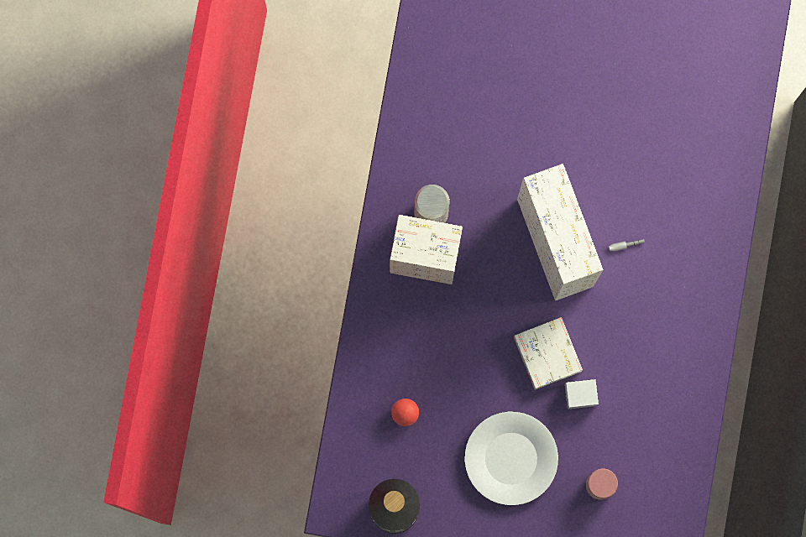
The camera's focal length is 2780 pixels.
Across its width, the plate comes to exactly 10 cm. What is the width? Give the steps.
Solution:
True span ≈ 10.0 cm (from the question)
Answer: 10.0 cm
